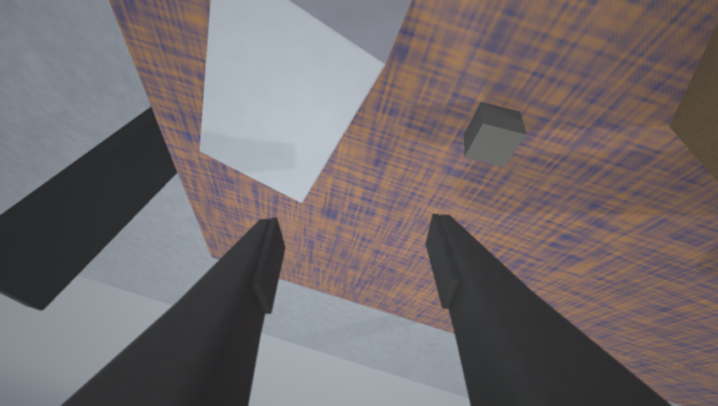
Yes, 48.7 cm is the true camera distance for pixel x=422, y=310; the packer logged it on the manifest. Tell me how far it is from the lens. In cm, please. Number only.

48.7

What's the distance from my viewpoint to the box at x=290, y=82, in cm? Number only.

12.4

